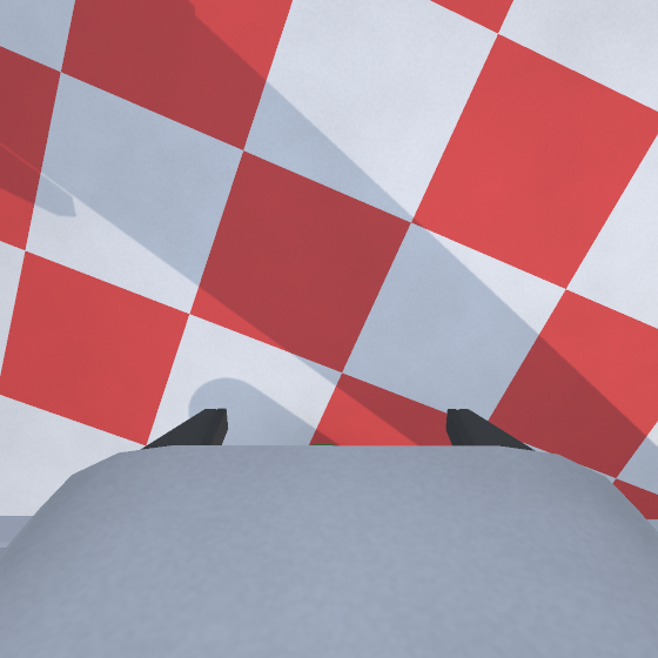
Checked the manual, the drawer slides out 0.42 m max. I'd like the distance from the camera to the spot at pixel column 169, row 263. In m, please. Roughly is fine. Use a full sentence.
Relative to the camera, the spot at pixel column 169, row 263 sits at a depth of 0.16 m.
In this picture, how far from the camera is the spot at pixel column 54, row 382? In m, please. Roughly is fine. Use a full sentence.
Measured from the camera, the spot at pixel column 54, row 382 is 0.17 m away.
